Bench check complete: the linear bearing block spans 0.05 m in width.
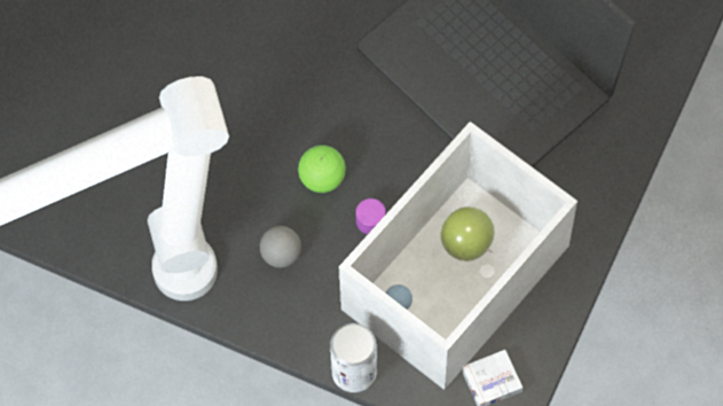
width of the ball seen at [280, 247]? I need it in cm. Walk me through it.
Depth ≈ 353.6 cm
Edge pixels: (260, 246), (300, 246)
Size in the image = 300 − 260 = 40 px
Focal length ≈ 2350 px
Actual size = depth × size in the image ÷ focal length = 353.6 × 40 ÷ 2350 = 6.0 cm
